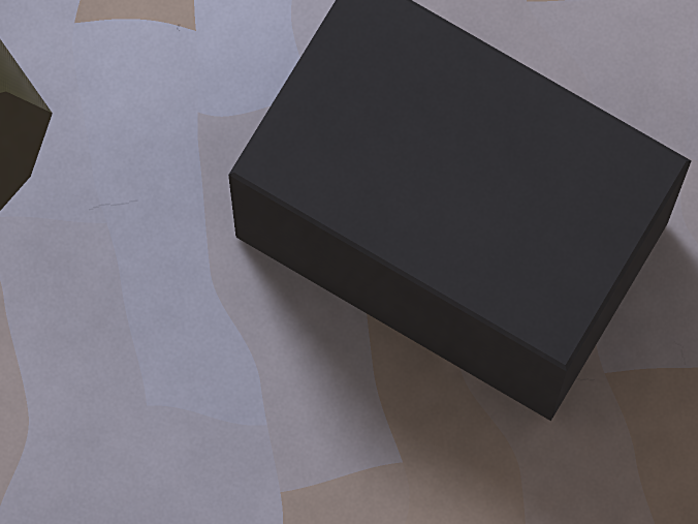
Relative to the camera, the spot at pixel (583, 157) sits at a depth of 77.1 cm.
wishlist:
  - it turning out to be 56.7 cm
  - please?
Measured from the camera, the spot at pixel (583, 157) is 77.1 cm away.
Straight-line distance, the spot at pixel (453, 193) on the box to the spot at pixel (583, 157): 2.6 cm.
